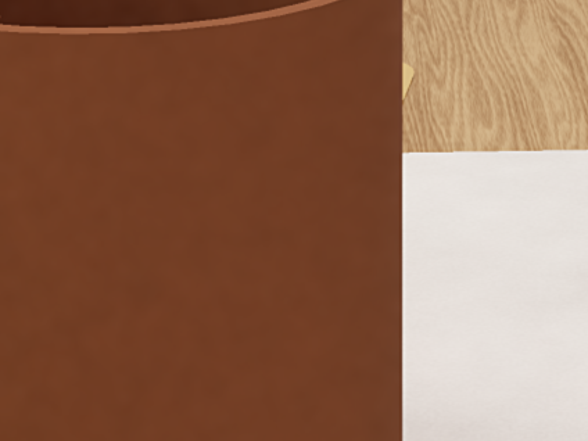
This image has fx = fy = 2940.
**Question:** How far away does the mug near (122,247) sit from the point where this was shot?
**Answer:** approximately 40.7 cm

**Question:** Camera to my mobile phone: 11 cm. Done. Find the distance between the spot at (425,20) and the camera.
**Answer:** approximately 402 cm

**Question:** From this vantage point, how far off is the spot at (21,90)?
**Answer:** approximately 40 cm

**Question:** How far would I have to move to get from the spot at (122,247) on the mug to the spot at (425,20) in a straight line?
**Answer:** approximately 363 cm

